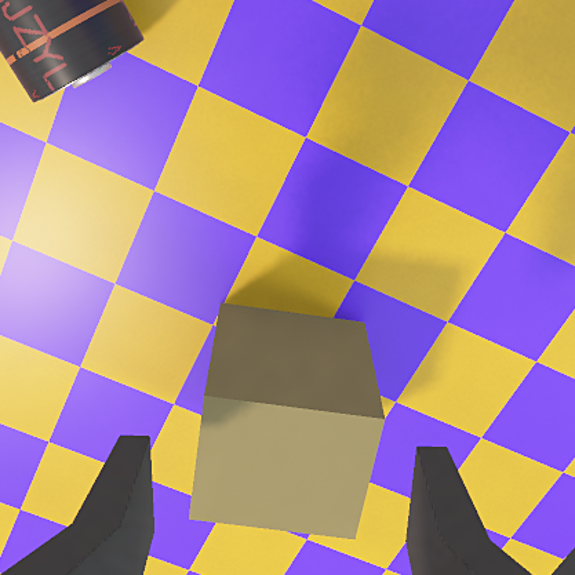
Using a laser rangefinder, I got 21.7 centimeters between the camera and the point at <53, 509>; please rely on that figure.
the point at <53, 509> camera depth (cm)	21.7
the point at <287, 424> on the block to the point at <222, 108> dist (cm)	7.1
